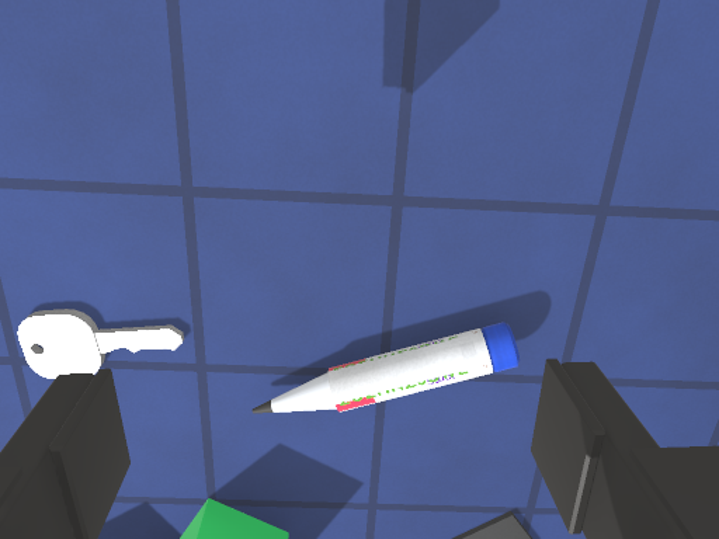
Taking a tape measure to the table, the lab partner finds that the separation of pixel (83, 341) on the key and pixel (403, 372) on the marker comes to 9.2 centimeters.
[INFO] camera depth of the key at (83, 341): 16.1 centimeters
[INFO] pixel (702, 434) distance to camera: 18.2 centimeters
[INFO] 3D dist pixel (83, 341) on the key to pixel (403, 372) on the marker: 9.2 centimeters
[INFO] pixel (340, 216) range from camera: 15 centimeters
